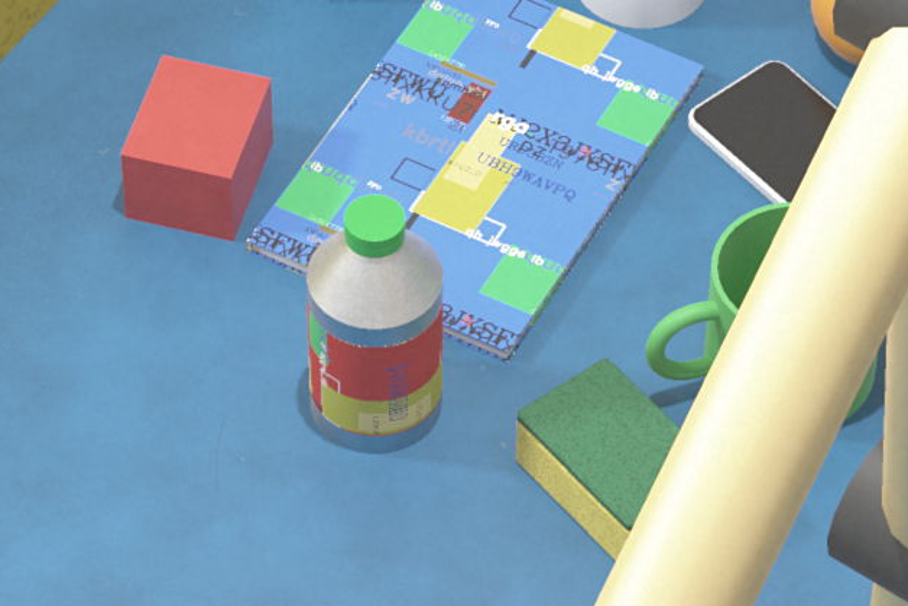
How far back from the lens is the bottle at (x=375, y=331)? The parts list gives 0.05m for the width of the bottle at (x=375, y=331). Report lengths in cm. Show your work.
Real size ≈ 5.0 cm, as given
Edge pixels: (308, 323), (441, 323)
Apparent size = 441 - 308 = 133 px
Focal length ≈ 4560 px
Depth = focal length × real size / apparent size = 4560 × 5.0 / 133 = 171.4 cm
